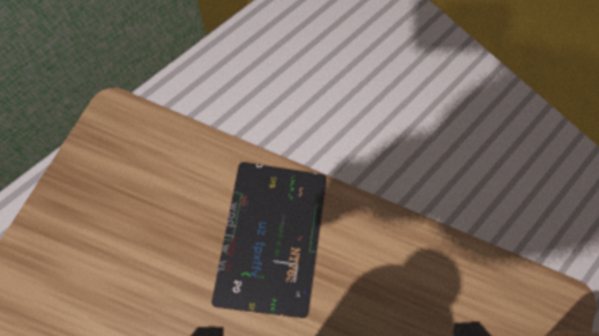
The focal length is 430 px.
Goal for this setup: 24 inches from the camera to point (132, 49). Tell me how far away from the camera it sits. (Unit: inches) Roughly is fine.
approximately 26 inches

